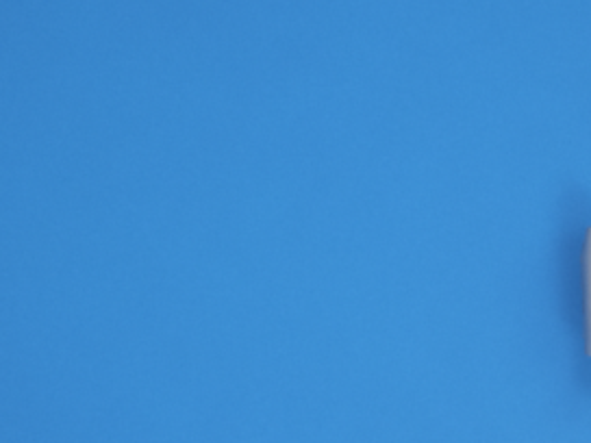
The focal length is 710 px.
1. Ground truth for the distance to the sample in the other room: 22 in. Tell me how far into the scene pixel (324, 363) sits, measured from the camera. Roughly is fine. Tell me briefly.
It's roughly 7 in from the lens.
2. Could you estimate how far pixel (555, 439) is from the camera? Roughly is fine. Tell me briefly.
Approximately 7 in.
